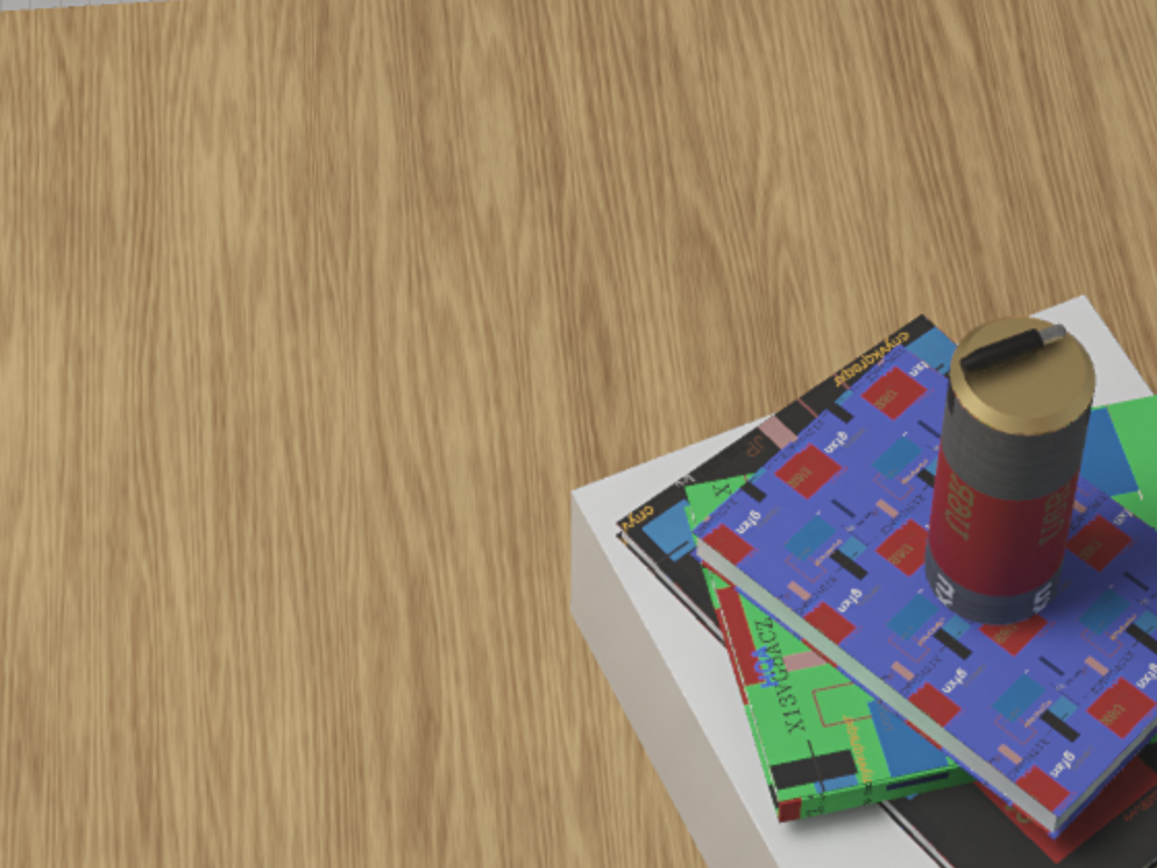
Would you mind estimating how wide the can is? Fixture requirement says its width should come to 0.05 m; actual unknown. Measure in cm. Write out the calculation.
Distance ≈ 134.2 cm
Opposite edges: (939, 461), (1076, 479)
Span in the image = √((1076 - 939)² + (479 - 461)²) = 138 px
Focal length ≈ 3640 px
Physical span = distance × span in the image / focal length = 134.2 × 138 / 3640 = 5.1 cm
